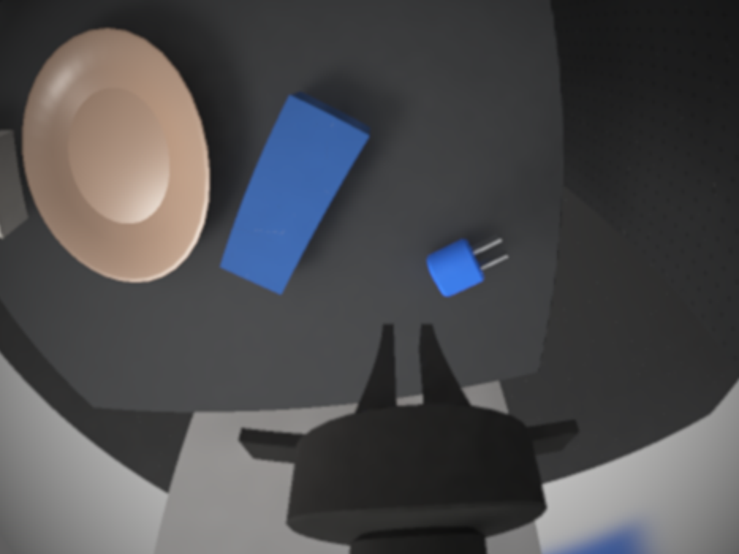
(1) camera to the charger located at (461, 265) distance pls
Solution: 18 cm, roughly.
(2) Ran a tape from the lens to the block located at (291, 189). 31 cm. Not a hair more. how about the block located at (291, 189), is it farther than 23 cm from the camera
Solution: yes
